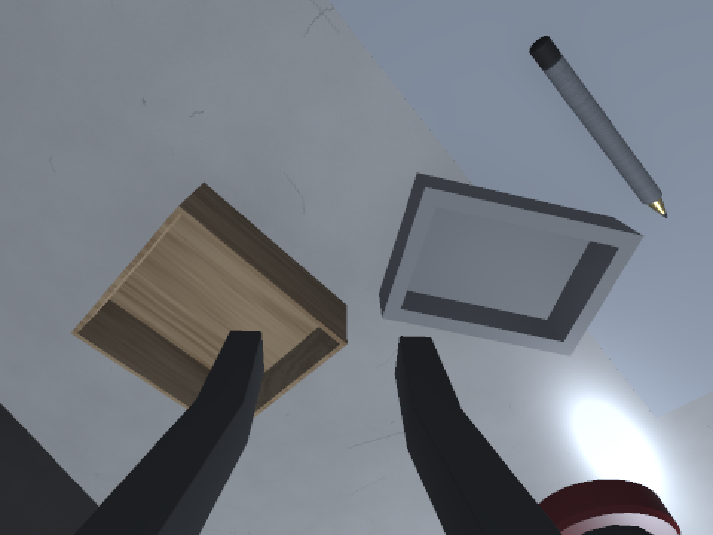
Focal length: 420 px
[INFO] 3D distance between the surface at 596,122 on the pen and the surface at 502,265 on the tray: 7 centimetres
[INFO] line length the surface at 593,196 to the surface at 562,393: 11.7 centimetres
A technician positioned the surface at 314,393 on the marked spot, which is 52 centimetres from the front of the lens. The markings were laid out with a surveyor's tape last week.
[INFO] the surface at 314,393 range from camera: 52 centimetres
